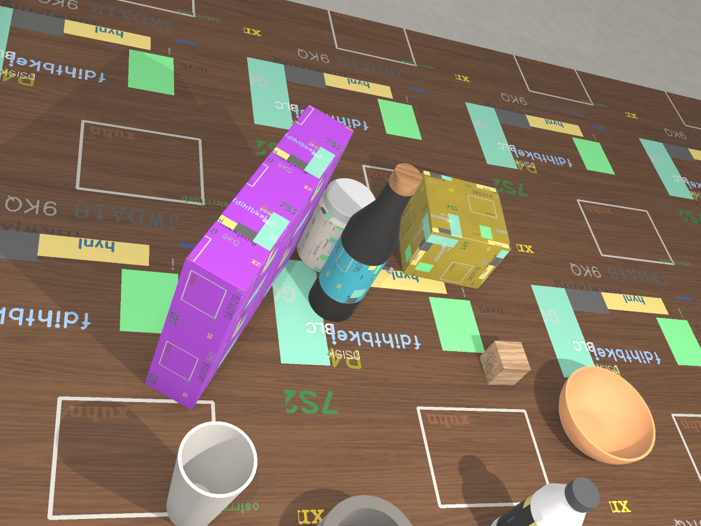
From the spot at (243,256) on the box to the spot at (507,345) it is 427 millimeters.
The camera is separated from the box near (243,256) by 627 millimeters.
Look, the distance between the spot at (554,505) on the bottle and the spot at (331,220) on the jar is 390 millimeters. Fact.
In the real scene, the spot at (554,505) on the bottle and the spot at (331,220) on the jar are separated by 390 millimeters, point to point.
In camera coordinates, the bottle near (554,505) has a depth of 717 millimeters.
